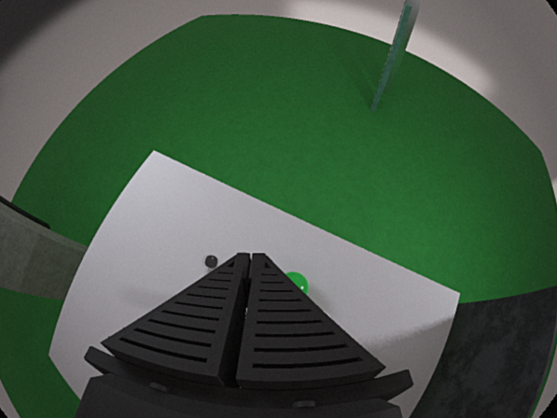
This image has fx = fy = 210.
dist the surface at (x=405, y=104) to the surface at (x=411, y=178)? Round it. About 107 cm.
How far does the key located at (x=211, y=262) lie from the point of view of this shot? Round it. About 39 cm.
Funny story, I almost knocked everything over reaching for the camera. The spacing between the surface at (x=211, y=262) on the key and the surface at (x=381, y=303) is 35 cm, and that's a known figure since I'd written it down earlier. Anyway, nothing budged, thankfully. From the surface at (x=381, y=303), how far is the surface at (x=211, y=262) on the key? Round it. 35 cm.
